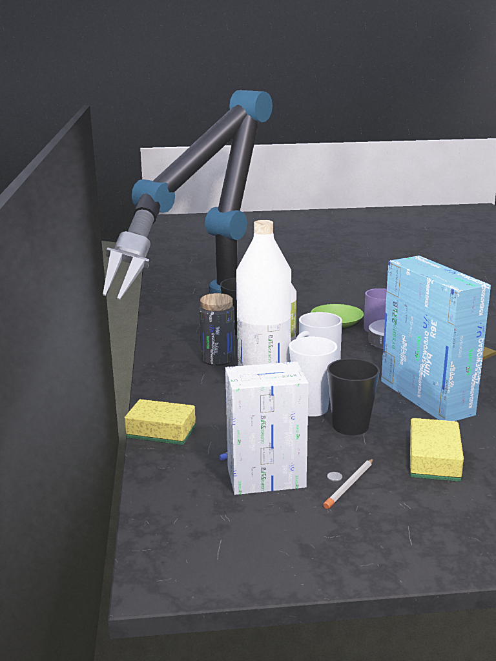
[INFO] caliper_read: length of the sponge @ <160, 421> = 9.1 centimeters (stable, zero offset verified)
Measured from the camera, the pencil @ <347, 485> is 86 centimeters away.
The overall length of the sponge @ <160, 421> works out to 9.1 centimeters.
